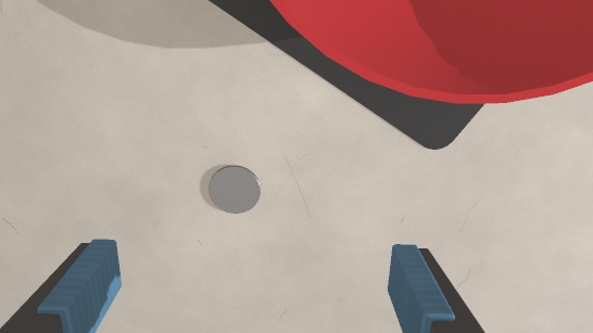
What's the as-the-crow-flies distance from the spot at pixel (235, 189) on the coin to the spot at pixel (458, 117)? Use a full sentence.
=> Measured in 3D, the distance from the spot at pixel (235, 189) on the coin to the spot at pixel (458, 117) is 10.3 cm.
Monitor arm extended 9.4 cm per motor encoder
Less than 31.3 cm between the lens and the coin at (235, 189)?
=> Yes.
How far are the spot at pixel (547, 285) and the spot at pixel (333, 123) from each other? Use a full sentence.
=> Going straight from the spot at pixel (547, 285) to the spot at pixel (333, 123) covers 13.9 cm.
